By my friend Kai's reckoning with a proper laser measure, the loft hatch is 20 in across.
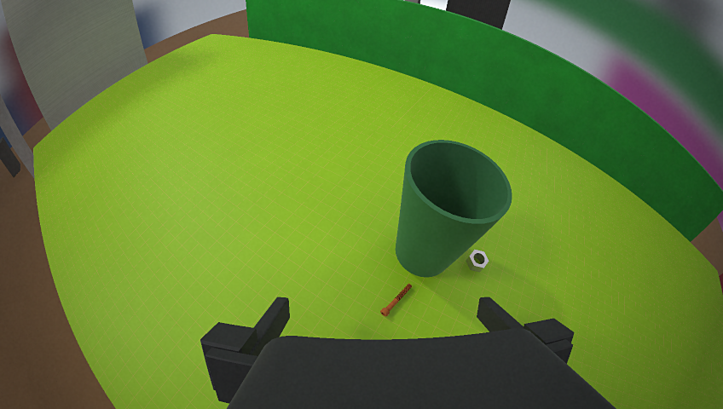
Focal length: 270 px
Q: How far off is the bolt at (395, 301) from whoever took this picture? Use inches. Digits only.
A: 7.4
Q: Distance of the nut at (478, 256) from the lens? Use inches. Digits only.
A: 8.6
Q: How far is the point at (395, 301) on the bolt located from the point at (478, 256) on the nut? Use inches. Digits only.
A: 3.4
